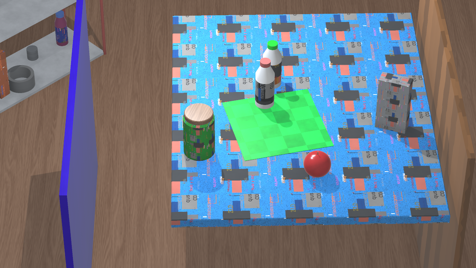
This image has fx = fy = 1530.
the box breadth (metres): 0.09
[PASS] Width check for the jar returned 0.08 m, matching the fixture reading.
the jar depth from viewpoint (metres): 3.9
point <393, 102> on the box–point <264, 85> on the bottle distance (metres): 0.35
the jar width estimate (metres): 0.08
